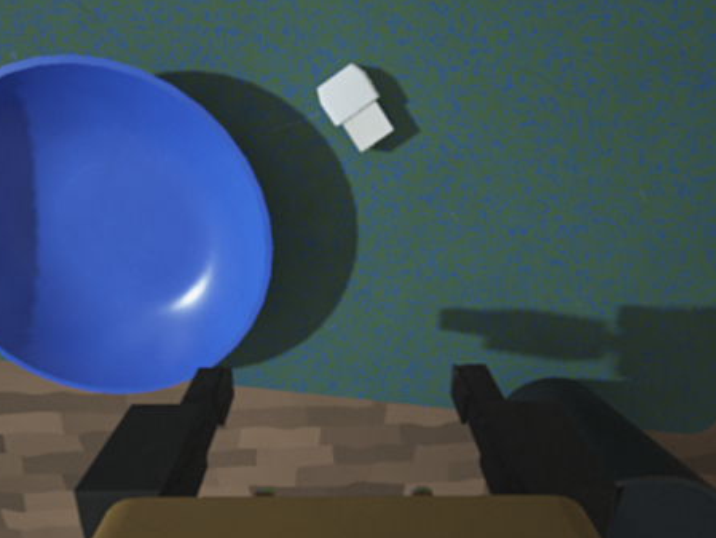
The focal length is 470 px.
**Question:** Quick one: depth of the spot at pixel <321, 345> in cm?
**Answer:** ~26.5 centimeters

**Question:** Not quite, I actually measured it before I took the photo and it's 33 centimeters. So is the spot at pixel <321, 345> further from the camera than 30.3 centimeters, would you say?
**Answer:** yes

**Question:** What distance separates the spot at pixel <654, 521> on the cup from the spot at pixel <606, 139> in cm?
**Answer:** ~23.8 centimeters

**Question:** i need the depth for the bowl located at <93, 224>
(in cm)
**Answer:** ~28.4 centimeters

